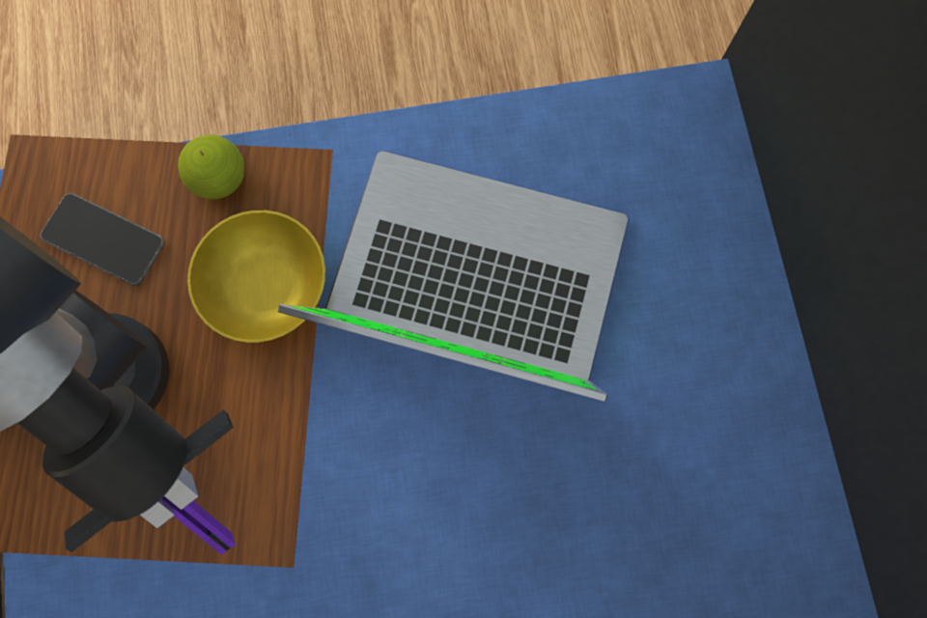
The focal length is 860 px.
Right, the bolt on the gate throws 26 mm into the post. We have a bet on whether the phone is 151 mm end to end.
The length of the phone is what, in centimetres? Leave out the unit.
14.4
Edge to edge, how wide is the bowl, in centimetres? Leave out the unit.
15.9
